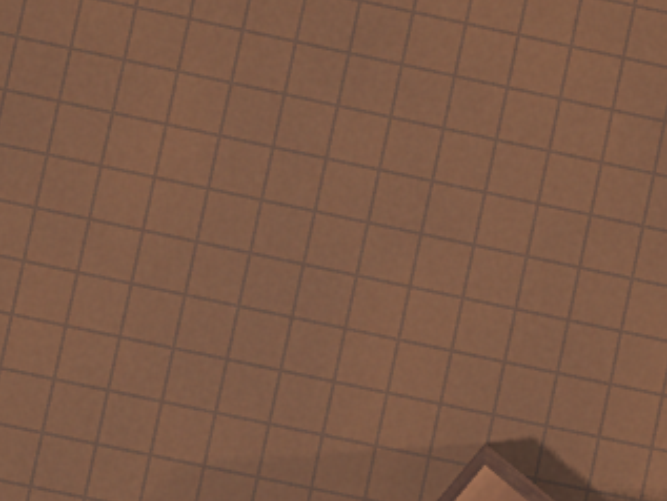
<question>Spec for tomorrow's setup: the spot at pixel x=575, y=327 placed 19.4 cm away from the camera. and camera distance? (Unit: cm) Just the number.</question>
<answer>24.9</answer>
